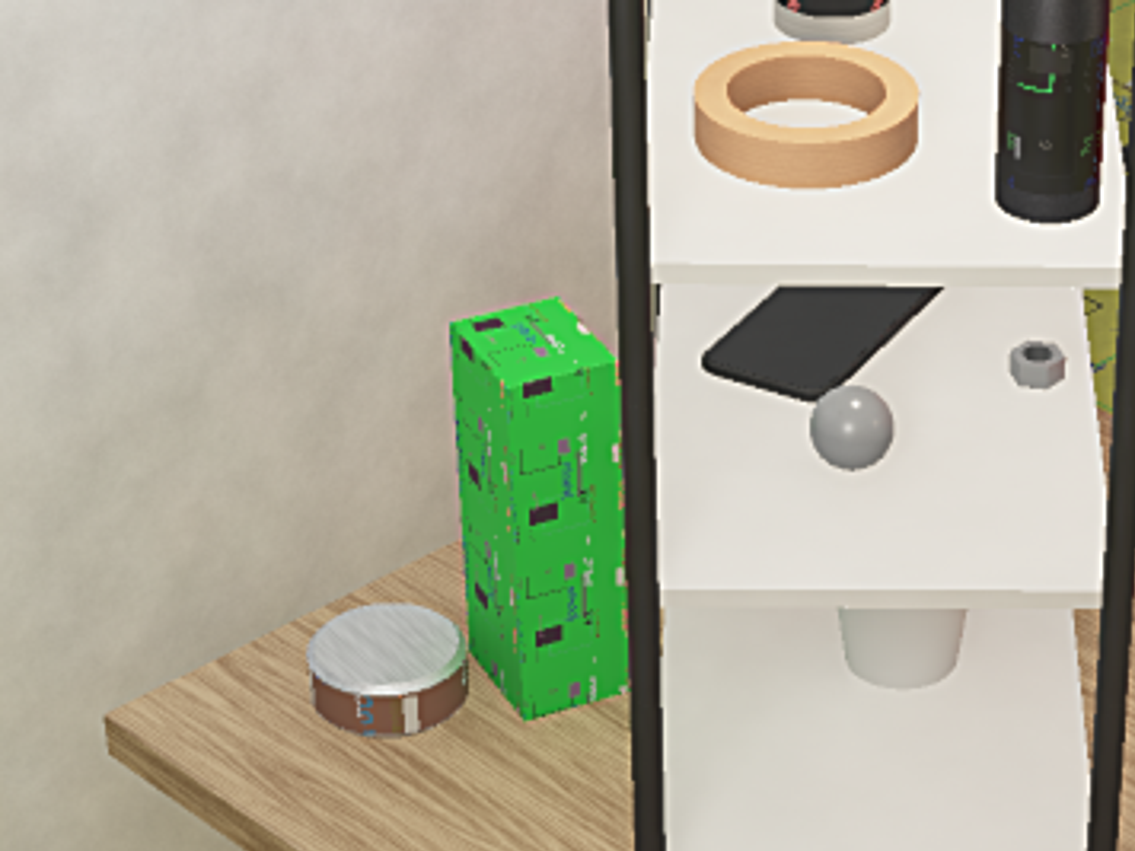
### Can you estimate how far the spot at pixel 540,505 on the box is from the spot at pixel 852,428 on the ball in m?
0.19 meters

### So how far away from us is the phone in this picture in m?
1.98 meters

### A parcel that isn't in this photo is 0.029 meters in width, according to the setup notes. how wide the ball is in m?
0.04 meters

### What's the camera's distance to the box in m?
1.95 meters

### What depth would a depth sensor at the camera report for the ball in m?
1.86 meters

